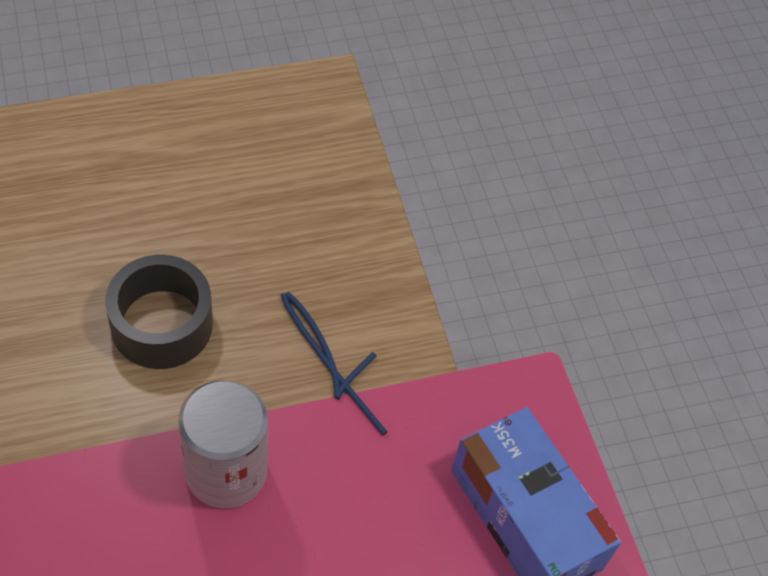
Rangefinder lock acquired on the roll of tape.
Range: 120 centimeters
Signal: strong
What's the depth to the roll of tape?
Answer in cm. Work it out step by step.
Distance from the camera = 120.0 cm (given)
So the depth is 120.0 cm.
